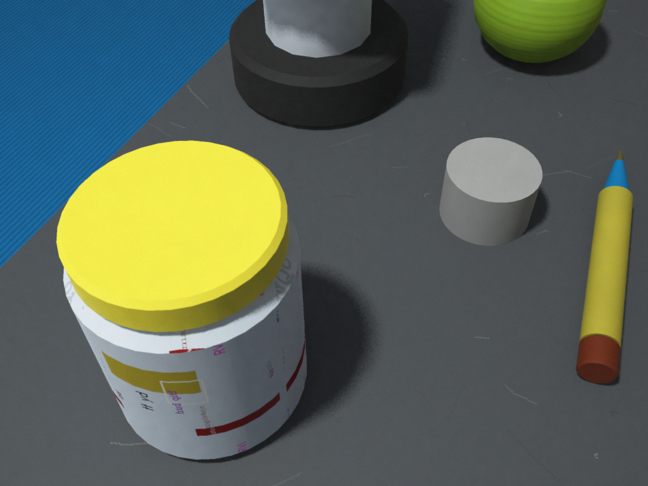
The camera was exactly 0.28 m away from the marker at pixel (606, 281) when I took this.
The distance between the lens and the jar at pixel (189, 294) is 0.181 m.
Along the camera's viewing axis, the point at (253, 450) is 0.251 m out.
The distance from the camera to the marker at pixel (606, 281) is 0.28 m.
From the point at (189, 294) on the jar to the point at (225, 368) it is 0.032 m.
